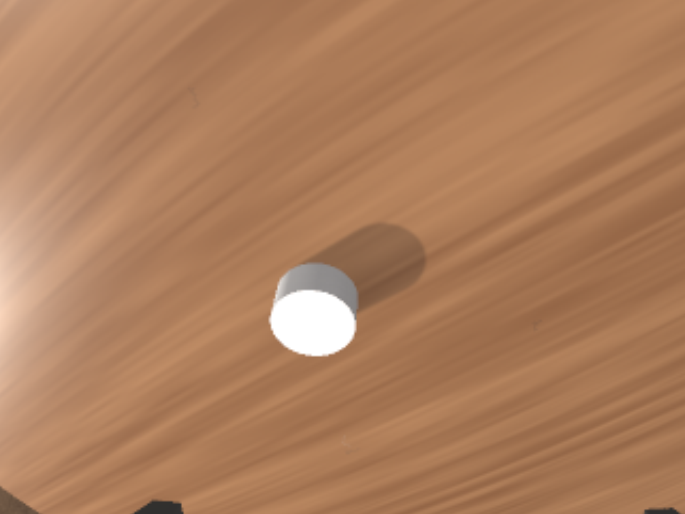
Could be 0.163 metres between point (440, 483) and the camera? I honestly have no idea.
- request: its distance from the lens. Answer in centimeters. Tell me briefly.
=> Maybe 20.9 centimetres.
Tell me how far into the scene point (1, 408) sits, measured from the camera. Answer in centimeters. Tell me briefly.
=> Approximately 20.4 centimetres.
